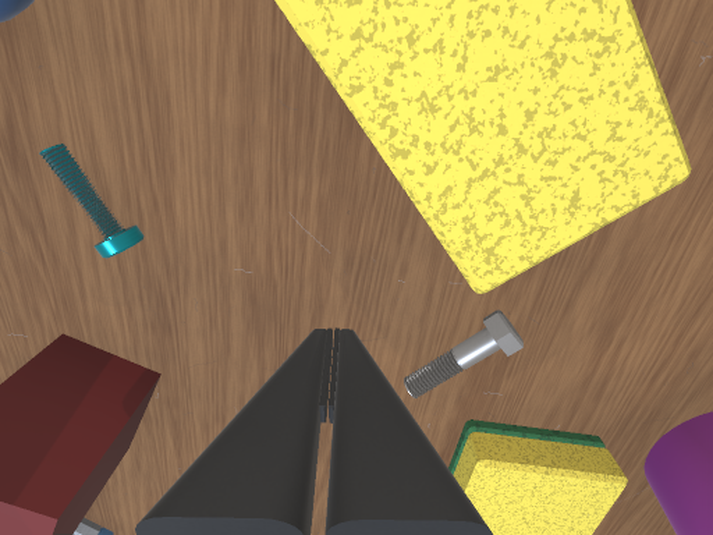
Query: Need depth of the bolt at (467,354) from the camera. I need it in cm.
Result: 14.9
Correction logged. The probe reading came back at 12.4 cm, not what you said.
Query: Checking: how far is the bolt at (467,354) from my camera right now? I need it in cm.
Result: 12.4
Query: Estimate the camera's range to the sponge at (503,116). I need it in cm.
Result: 7.4
